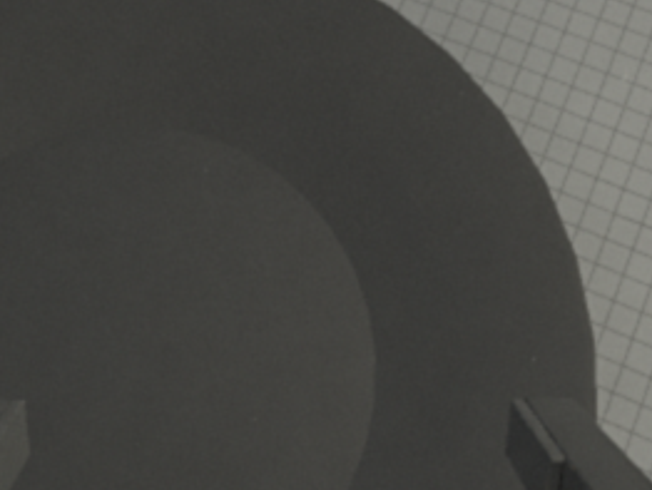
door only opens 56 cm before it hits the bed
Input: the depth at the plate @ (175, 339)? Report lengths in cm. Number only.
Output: 21.6
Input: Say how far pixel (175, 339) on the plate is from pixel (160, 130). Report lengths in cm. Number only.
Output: 6.4
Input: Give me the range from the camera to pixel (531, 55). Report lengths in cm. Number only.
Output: 24.8
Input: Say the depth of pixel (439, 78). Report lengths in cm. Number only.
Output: 22.1
